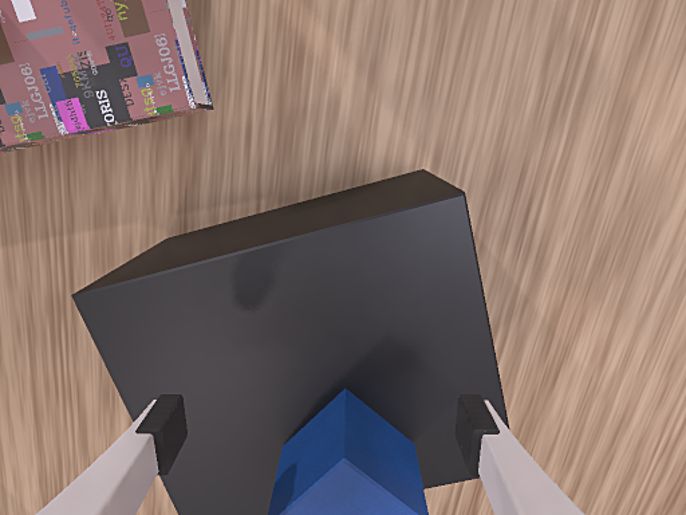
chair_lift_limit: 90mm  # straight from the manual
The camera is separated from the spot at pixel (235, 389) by 153mm.
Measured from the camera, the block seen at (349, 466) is 119mm away.
